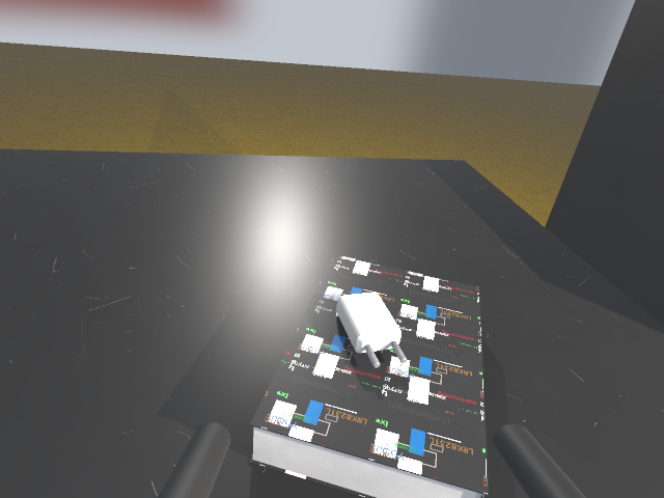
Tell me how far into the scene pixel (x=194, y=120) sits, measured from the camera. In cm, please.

It's roughly 269.7 cm from the lens.

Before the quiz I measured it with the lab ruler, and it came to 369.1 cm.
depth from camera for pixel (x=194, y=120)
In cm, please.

From what you told me, 369.1 cm.

